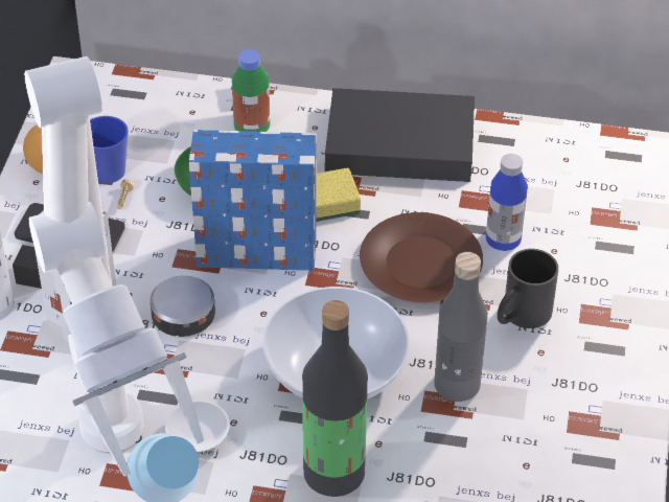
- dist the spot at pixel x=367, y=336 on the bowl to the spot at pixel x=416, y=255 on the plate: 0.17 m.
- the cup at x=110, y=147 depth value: 2.47 m.
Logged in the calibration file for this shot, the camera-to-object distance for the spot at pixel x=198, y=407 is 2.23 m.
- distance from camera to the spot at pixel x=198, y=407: 2.23 m.
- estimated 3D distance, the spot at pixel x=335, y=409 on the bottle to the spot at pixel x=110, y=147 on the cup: 0.62 m.
